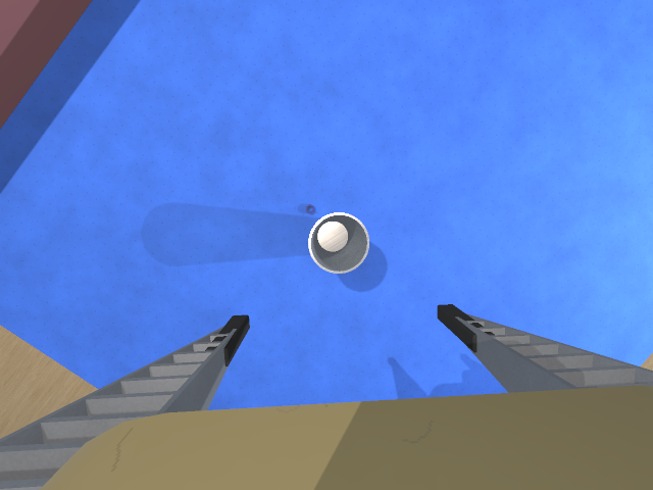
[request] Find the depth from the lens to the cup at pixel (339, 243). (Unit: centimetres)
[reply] About 49.7 cm
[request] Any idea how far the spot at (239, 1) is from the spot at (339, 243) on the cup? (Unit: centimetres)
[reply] About 38.2 cm
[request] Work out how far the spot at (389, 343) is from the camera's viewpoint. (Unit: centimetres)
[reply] About 52.5 cm
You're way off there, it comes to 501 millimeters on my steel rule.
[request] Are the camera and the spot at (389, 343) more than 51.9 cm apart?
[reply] No
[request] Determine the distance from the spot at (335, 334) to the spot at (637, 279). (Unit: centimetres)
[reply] About 50.4 cm
